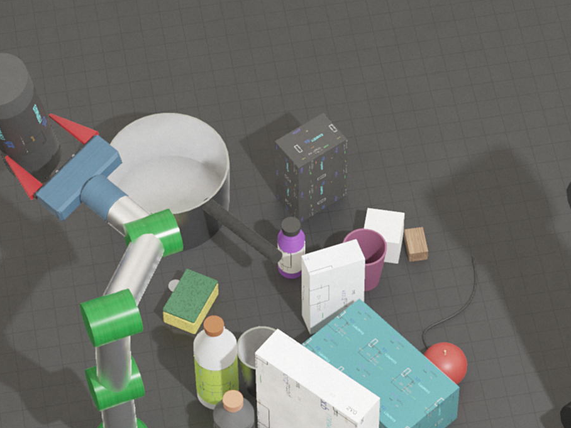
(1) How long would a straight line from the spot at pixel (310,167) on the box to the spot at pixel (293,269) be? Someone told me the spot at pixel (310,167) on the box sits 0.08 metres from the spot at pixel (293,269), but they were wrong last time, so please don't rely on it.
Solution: 0.17 metres
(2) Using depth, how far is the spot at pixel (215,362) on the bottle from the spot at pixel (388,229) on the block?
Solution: 0.41 metres
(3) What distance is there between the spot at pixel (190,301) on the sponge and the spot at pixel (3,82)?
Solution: 0.55 metres
